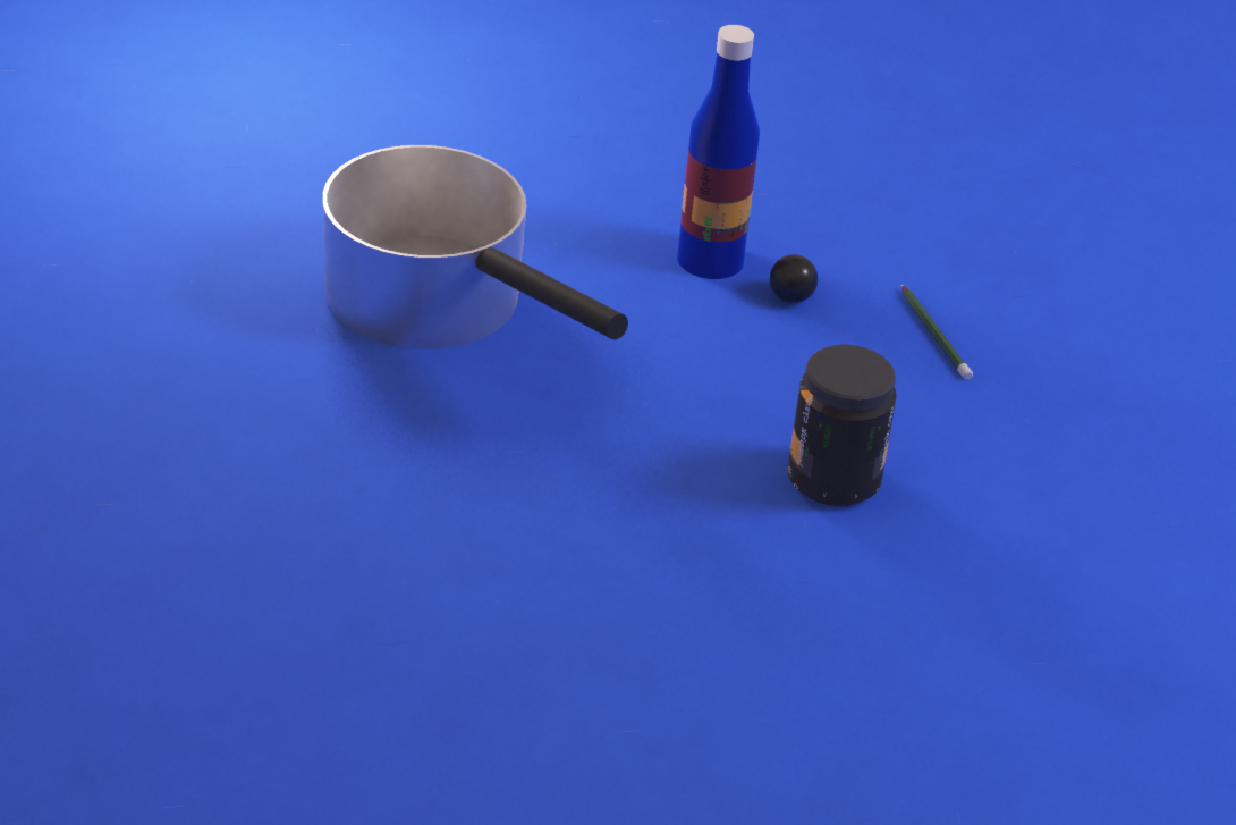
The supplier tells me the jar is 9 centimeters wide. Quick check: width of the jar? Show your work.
Actual size ≈ 9.0 cm (from the question)
No estimate is needed, so the answer is 9.0 cm.
